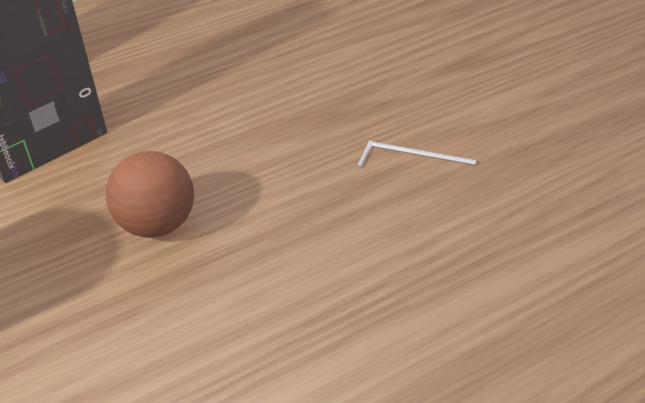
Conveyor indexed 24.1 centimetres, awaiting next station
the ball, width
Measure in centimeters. About 5.5 centimeters.
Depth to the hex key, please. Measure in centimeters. About 60.9 centimeters.
